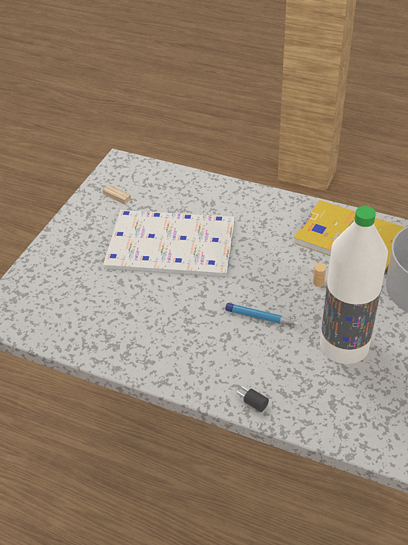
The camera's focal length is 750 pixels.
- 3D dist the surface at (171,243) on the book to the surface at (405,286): 18.6 inches
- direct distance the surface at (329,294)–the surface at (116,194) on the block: 24 inches
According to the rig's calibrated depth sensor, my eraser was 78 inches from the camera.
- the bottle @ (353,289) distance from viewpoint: 46.3 inches
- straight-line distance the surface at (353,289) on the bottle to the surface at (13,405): 58.8 inches
